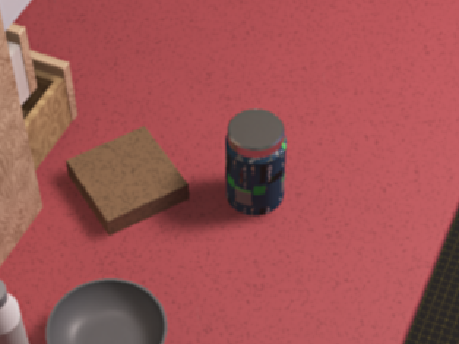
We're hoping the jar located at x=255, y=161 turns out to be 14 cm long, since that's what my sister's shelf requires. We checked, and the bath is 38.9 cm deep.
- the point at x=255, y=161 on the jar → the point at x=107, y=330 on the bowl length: 23.3 cm.
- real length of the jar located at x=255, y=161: 11.9 cm.
